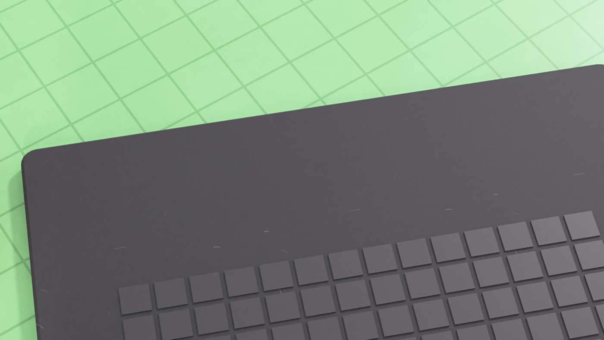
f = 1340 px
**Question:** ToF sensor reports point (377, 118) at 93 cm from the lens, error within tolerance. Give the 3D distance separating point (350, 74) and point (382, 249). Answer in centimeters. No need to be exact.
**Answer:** 16

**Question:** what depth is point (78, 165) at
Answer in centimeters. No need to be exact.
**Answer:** 91

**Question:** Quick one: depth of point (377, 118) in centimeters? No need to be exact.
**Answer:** 93

